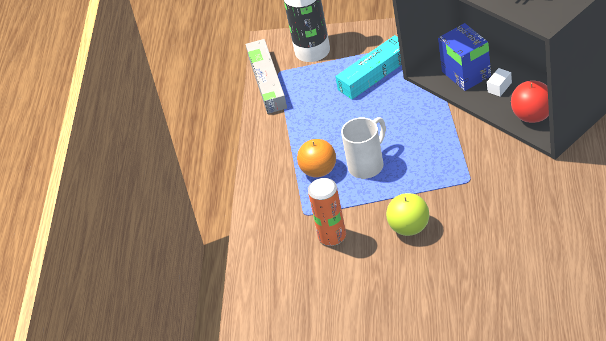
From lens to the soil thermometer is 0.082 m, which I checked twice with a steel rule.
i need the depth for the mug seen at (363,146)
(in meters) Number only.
2.78
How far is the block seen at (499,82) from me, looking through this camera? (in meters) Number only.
2.92
